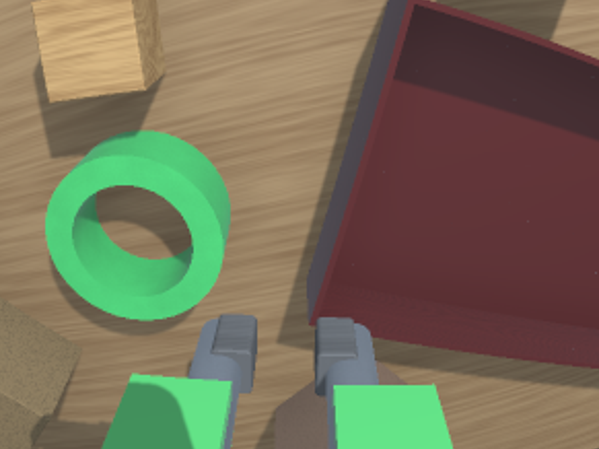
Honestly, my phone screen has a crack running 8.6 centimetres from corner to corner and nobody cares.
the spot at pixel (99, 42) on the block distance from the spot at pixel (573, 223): 33.5 centimetres
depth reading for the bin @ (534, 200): 37.5 centimetres
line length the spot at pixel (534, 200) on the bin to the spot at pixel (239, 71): 21.7 centimetres
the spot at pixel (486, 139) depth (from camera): 35.5 centimetres
